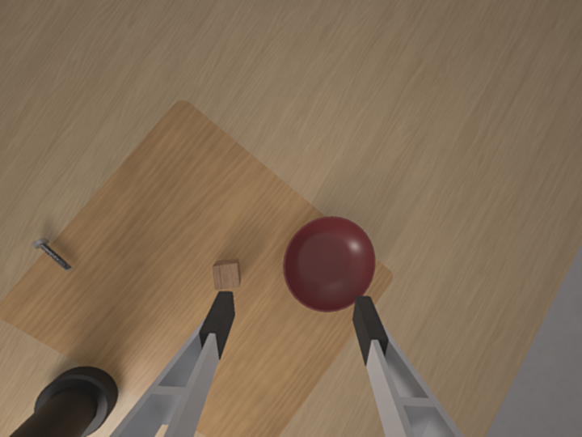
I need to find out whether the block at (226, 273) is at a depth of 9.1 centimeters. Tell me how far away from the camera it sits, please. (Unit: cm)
31.2 centimeters
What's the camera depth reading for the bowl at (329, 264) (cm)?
36.7 centimeters
